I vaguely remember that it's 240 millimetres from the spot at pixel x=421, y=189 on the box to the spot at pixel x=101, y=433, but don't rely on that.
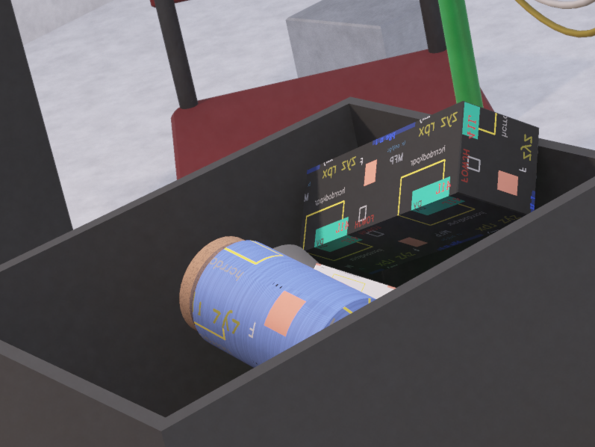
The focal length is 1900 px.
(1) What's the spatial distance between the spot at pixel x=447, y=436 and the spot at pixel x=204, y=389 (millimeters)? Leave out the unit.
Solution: 295
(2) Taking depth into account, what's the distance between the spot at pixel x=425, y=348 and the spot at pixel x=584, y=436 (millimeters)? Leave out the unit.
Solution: 172
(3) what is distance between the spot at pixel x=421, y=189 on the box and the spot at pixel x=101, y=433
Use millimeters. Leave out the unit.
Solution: 311
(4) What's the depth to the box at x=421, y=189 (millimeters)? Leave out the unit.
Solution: 1302
